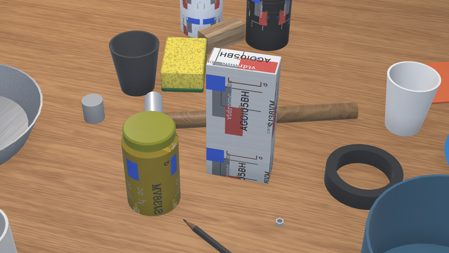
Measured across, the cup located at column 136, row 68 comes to 6.7 cm.
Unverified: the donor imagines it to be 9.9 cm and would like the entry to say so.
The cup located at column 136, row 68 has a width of 6.7 cm.
